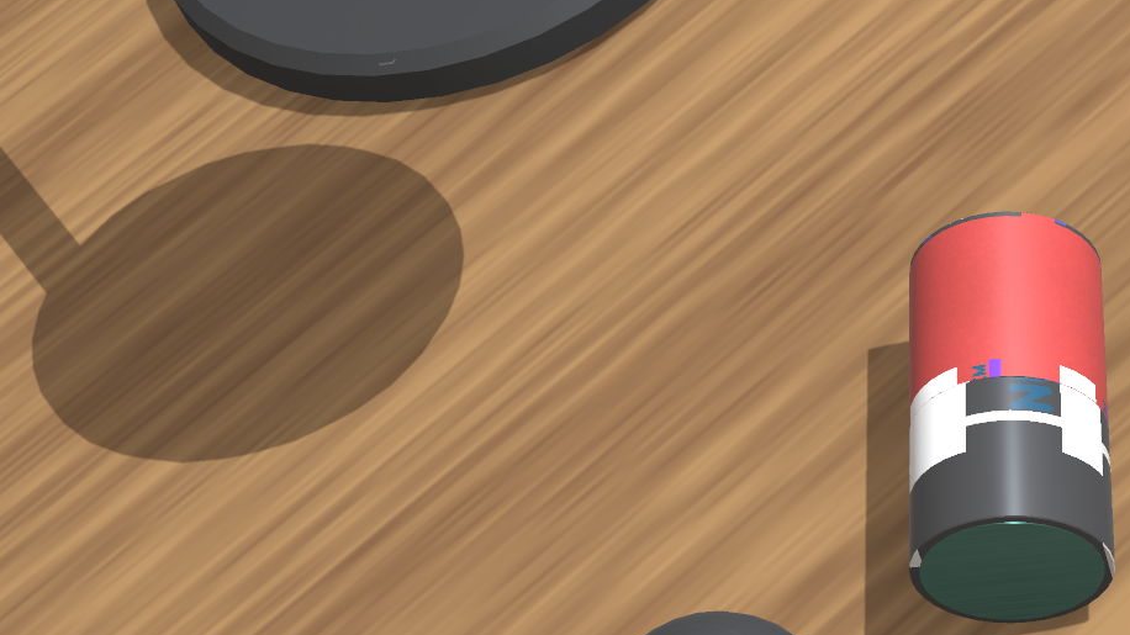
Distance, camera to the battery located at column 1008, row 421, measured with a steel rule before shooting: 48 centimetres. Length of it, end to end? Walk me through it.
Distance = 48.0 cm, as given
Edge pixels: (1012, 212), (1012, 622)
Apparent size = 622 - 212 = 410 px
Focal length ~ 2880 px
Actual size = distance * apparent size / focal length = 48.0 * 410 / 2880 = 6.8 cm
